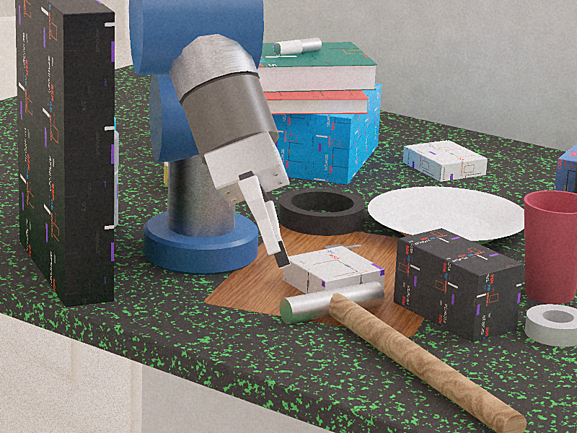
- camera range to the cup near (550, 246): 5.3 feet
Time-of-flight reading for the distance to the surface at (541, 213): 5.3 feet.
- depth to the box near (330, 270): 5.4 feet
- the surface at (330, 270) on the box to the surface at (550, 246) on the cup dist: 0.8 feet
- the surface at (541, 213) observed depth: 5.3 feet
